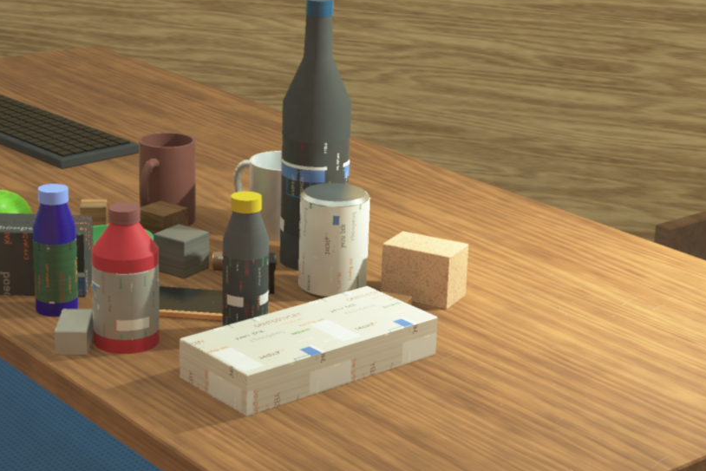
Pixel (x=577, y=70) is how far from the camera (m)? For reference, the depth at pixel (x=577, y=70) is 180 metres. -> It looks closer to 4.1 metres, so I'd double-check that 180 metres.
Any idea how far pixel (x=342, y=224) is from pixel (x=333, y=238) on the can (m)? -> 0.02 metres
